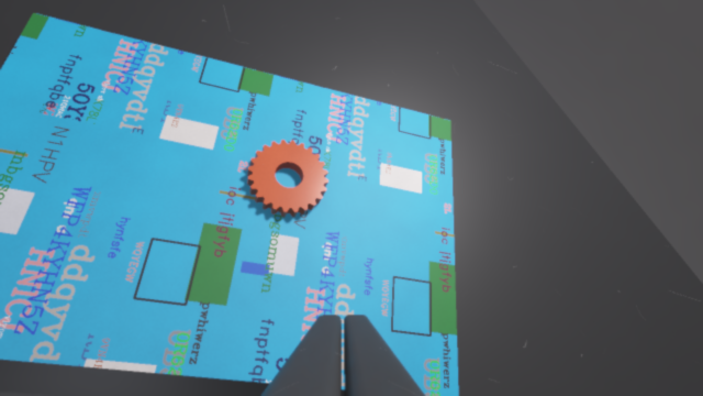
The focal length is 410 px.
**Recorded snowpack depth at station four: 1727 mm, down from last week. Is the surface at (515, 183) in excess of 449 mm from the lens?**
No

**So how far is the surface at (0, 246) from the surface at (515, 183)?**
281 mm

